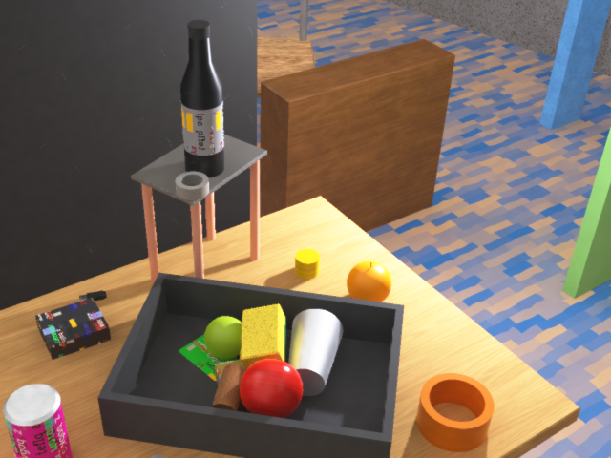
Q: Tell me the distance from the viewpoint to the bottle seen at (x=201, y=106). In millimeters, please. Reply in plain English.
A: I'd estimate 1137 mm.
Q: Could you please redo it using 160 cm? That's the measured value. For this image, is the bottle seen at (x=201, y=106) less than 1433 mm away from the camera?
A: No.
